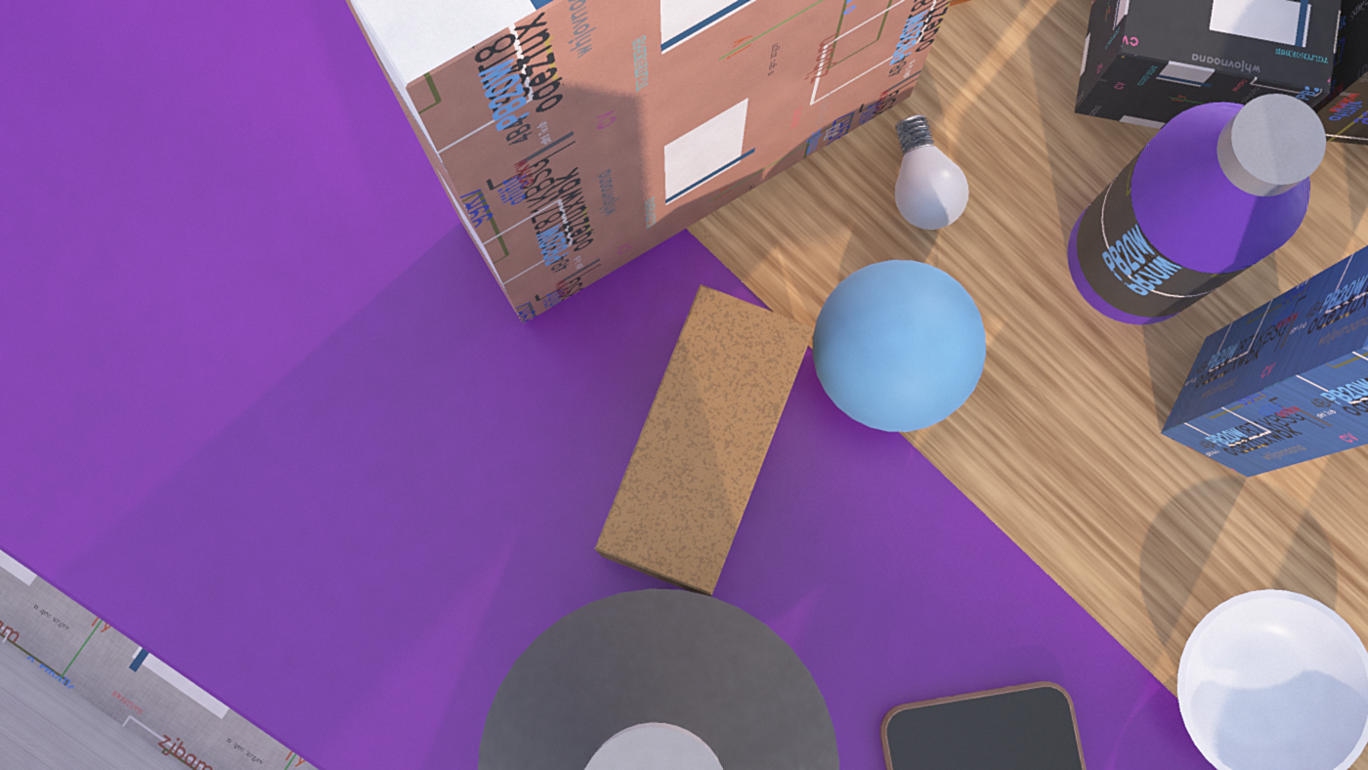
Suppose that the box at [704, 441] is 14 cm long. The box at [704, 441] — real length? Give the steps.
Real span = 14.0 cm (as stated)
Answer: 14.0 cm
